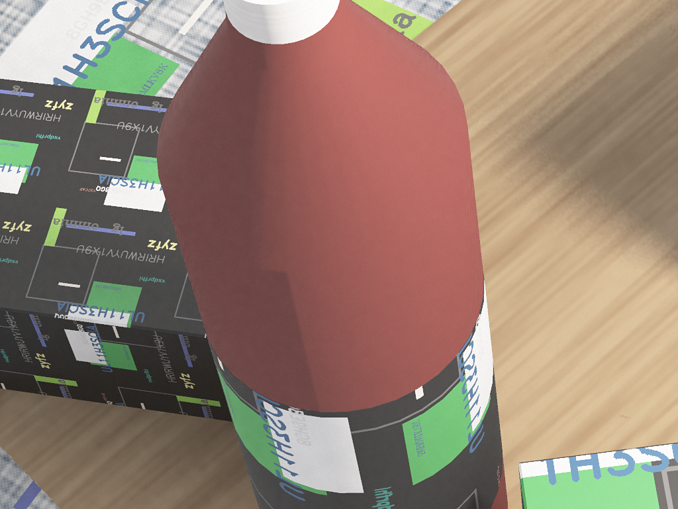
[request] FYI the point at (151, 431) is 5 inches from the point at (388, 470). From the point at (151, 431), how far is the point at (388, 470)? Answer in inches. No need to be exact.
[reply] 5
